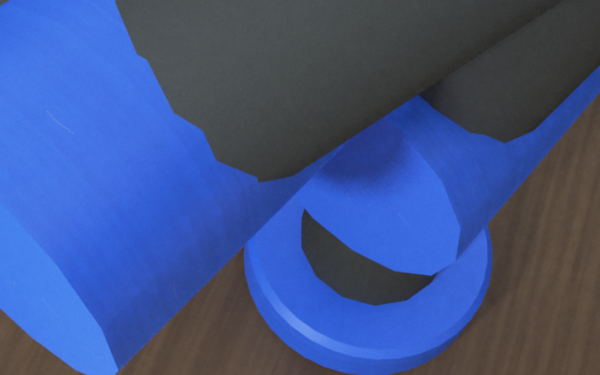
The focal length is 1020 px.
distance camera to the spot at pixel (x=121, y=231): 26 centimetres
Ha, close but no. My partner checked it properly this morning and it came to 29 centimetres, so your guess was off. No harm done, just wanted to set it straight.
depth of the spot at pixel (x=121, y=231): 29 centimetres
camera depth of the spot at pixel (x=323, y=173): 48 centimetres
